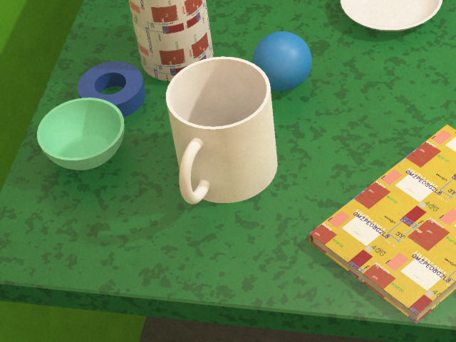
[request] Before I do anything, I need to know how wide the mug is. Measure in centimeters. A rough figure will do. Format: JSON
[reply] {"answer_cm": 9}
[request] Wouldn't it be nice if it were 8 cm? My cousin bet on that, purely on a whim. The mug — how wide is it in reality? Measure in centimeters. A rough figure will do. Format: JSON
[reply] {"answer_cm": 9}
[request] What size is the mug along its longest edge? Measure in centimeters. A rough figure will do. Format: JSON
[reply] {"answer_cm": 13}
